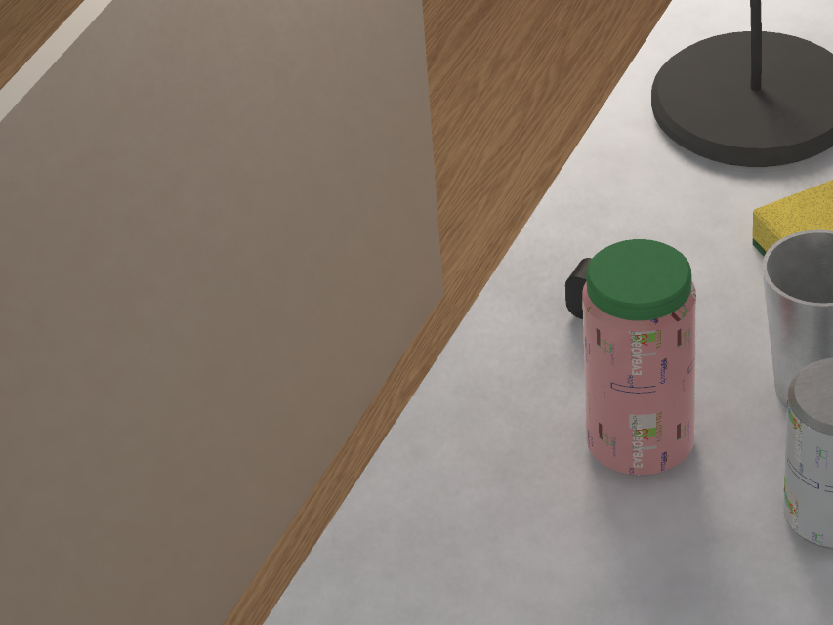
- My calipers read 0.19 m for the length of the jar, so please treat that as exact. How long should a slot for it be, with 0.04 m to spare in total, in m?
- 0.23 m.
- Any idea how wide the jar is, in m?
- ~0.08 m.
